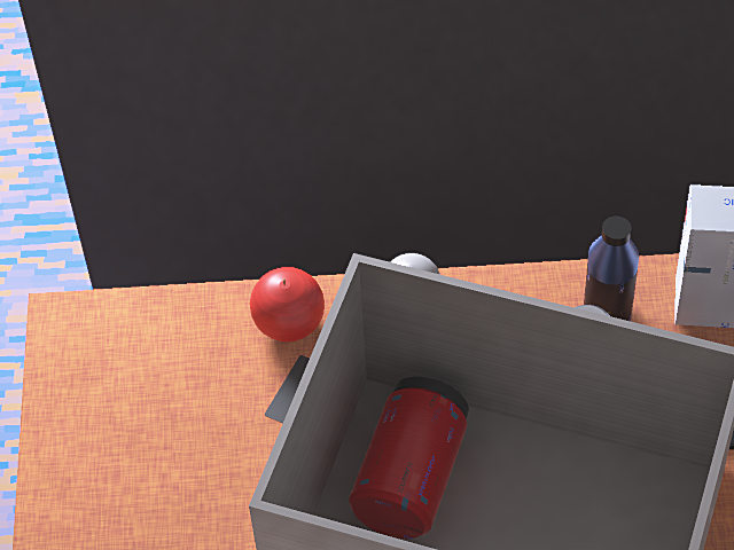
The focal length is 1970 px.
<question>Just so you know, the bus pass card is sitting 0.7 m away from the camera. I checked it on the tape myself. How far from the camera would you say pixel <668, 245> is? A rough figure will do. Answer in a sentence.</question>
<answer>The distance between the lens and pixel <668, 245> is 2.8 m.</answer>
